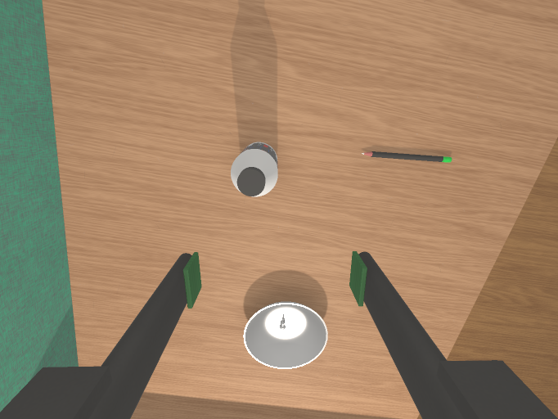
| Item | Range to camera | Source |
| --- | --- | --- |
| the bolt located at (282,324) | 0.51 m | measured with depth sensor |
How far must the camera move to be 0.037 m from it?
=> 0.473 m
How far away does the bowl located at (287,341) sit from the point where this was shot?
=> ~0.534 m
